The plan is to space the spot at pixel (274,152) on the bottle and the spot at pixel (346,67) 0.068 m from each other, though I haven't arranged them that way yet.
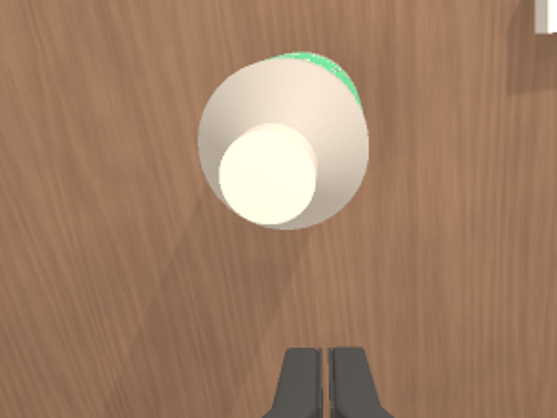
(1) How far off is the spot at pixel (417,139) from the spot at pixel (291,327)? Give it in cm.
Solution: Around 14.8 cm.
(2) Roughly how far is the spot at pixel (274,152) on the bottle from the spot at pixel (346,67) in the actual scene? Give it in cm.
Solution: Around 14.5 cm.
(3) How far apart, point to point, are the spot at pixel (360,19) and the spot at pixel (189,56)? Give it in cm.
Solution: Around 9.6 cm.
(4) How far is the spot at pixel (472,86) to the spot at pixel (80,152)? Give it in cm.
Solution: Around 23.2 cm.
